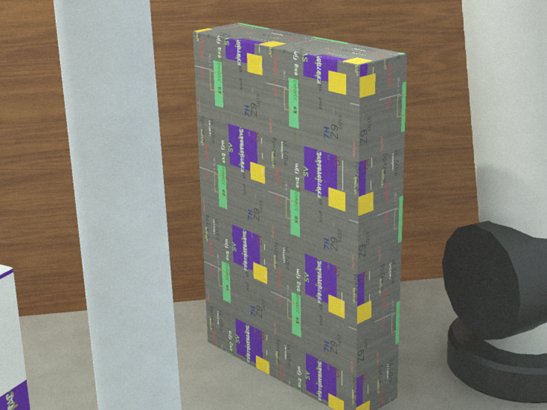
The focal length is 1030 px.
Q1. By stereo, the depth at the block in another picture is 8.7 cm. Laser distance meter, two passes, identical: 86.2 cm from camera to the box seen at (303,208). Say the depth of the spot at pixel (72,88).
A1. 46.9 cm

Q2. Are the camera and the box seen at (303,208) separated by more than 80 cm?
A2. yep

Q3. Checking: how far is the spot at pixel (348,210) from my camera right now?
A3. 82.2 cm

